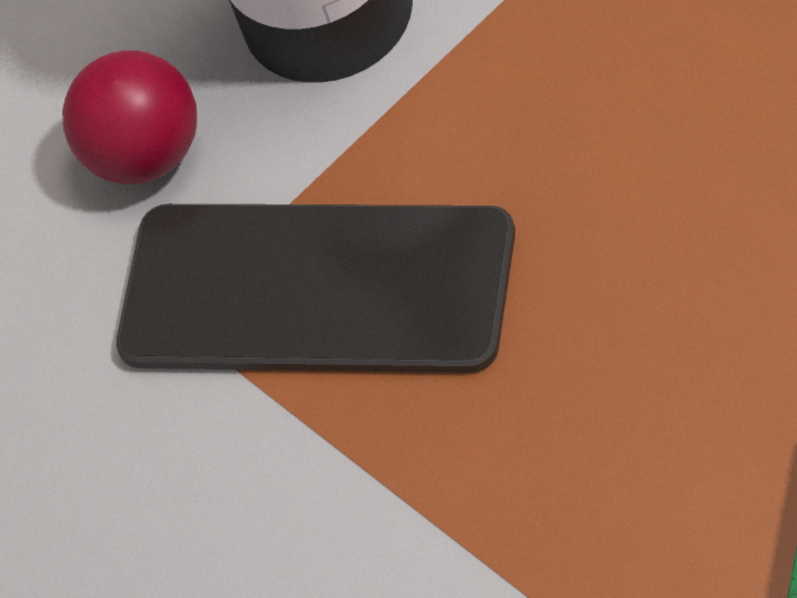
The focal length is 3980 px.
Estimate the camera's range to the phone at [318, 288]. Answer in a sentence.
It's roughly 1.65 metres from the lens.
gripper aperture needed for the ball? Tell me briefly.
0.06 metres or so.
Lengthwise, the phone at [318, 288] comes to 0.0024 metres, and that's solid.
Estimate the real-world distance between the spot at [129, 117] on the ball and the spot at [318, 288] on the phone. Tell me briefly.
Roughly 0.11 metres.
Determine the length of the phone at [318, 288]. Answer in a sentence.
About 0.16 metres, going by the photo. Is 0.0024 metres a typo?
